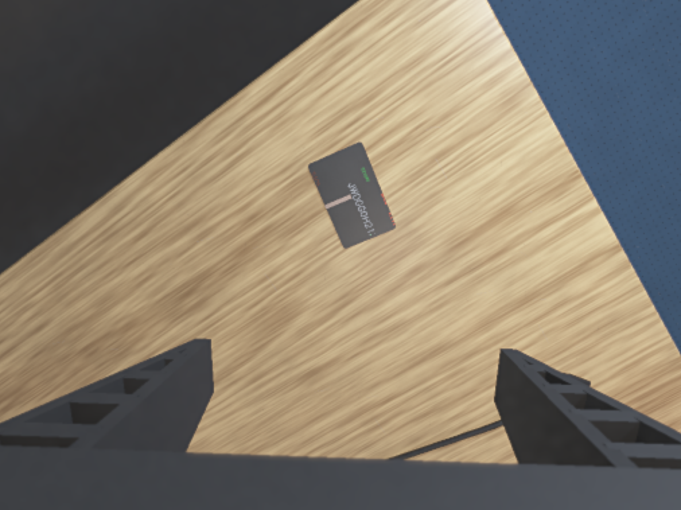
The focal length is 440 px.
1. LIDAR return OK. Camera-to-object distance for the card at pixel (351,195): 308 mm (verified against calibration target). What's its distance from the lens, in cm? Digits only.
30.8
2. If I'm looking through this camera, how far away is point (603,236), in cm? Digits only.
30.6
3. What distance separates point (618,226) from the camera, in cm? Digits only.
99.1
